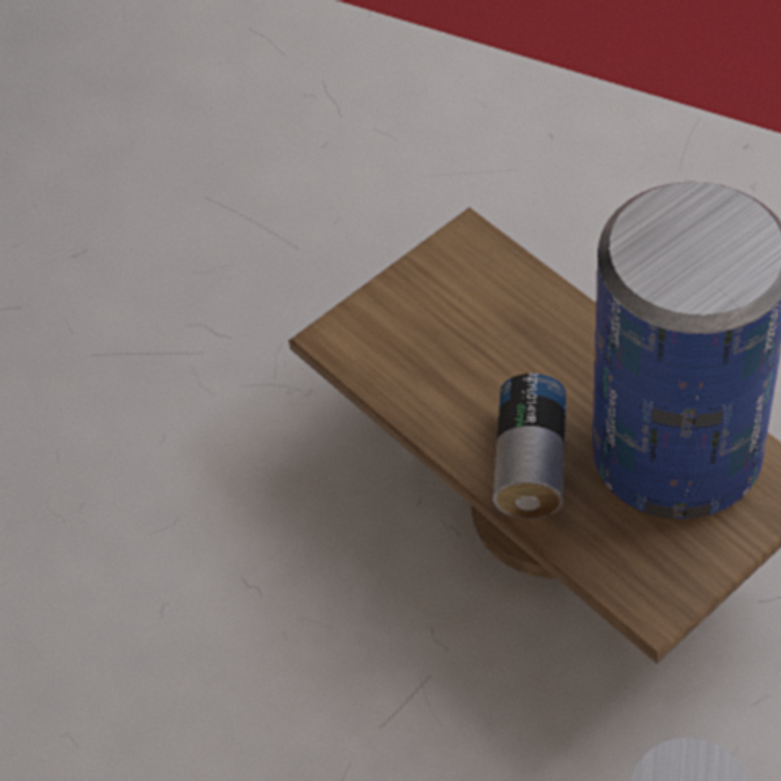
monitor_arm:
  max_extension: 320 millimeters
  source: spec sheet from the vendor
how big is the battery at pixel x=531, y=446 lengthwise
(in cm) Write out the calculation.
Distance: about 67.6 cm
Edges: (526, 518), (535, 375)
Size in pixels = sqrt((535 - 526)^2 + (518 - 375)^2) = 143 px
Focal length: about 1790 px
Real size = distance * size in pixels / focal length = 67.6 * 143 / 1790 = 5.4 cm
